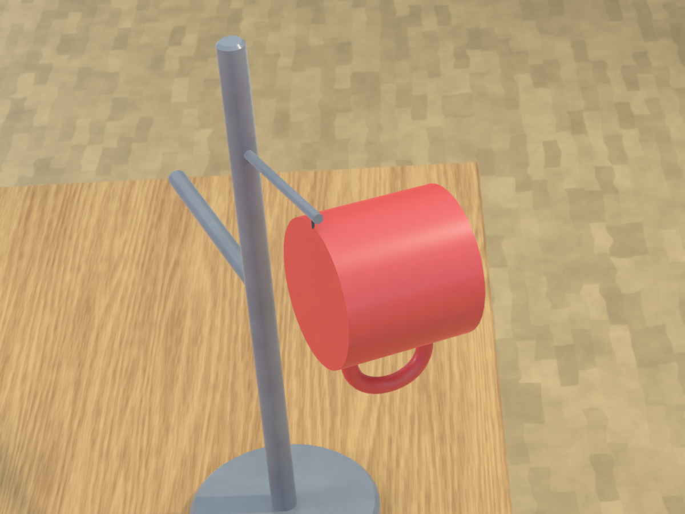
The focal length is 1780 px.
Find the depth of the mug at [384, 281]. About 93.5 cm
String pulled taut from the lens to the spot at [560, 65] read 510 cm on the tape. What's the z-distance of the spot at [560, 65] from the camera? 510 cm
